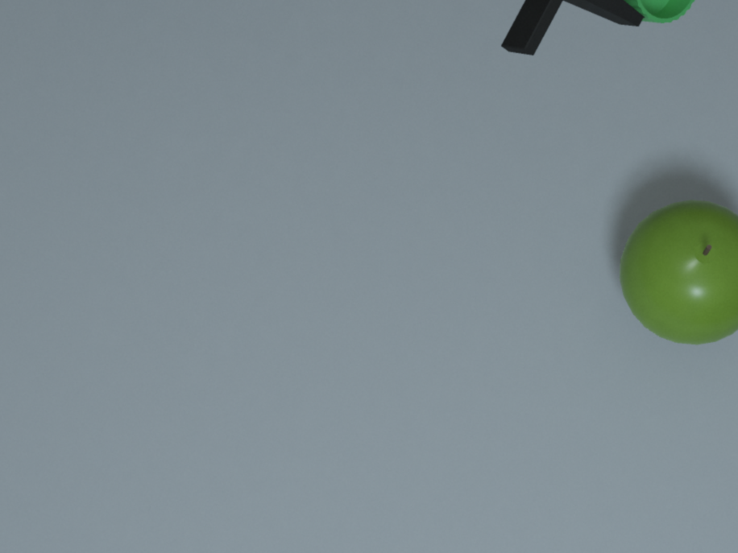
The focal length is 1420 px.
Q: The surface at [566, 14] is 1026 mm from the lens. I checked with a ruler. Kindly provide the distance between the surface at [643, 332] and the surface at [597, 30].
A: 226 mm
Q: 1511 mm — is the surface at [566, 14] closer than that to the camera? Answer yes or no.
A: Yes
